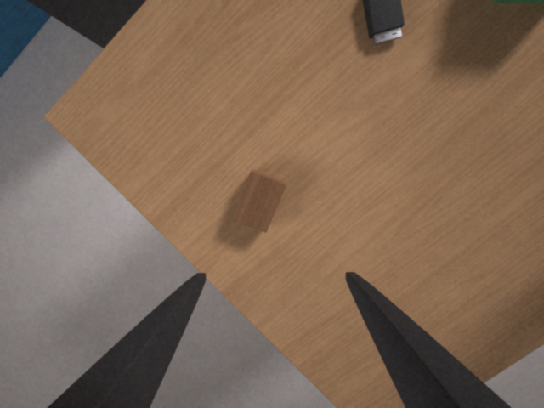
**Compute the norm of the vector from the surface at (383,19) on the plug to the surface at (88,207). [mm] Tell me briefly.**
About 1219 millimeters.

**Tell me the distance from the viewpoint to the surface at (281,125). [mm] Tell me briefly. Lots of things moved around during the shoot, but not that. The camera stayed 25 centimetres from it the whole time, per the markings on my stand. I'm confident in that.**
That's 250 millimeters.

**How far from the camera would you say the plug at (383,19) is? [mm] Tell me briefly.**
The depth is 221 millimeters.

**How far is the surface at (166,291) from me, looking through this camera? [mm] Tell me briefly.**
1127 millimeters.

